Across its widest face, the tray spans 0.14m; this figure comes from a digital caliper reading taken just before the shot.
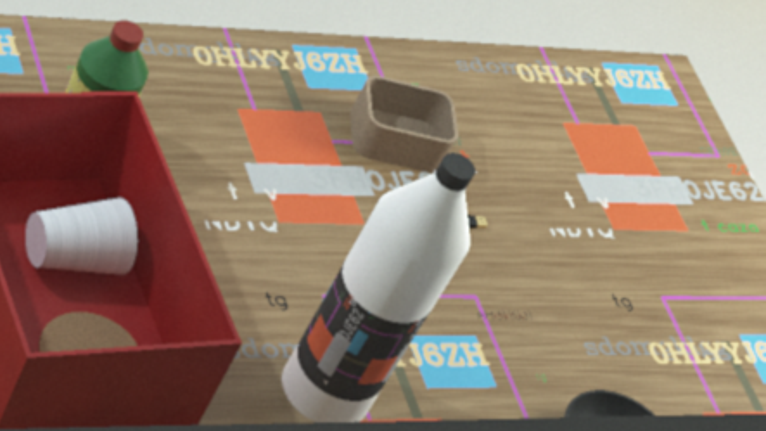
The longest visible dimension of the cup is 0.12m.
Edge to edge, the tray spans 0.14m.
